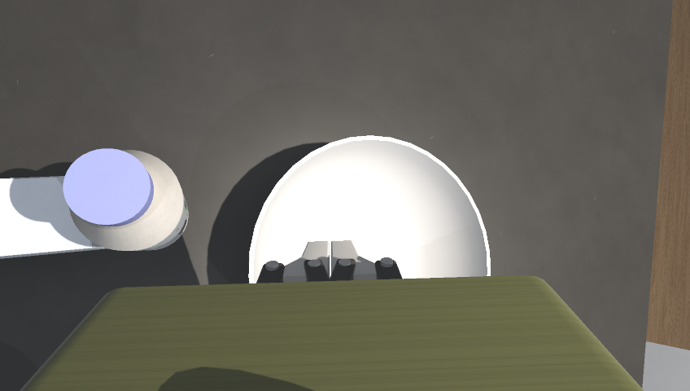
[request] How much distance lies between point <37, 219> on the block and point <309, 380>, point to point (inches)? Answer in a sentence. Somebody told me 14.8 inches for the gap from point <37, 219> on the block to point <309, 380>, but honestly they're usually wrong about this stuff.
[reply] A string stretched from point <37, 219> on the block to point <309, 380> would measure 8.6 inches.
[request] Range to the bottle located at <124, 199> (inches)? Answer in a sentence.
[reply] The bottle located at <124, 199> sits 6.4 inches from the camera.
